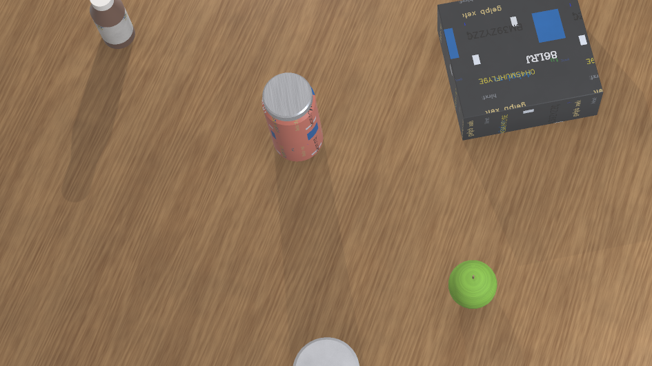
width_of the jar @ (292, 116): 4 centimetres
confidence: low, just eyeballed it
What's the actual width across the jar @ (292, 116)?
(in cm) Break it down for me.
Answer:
Depth ≈ 172.3 cm
Opposite edges: (267, 123), (317, 110)
Apparent span = √((317 − 267)² + (123 − 110)²) = 52 px
Focal length ≈ 1340 px
Real span = depth × apparent span / focal length = 172.3 × 52 / 1340 = 6.7 cm
